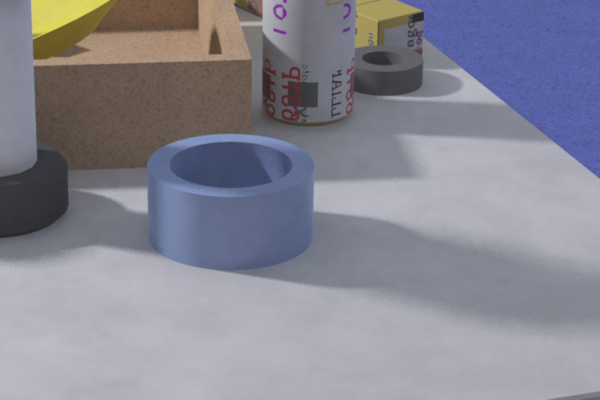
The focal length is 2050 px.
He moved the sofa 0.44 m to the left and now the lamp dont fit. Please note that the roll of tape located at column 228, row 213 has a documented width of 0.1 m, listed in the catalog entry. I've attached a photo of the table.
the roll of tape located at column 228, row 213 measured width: 0.1 m
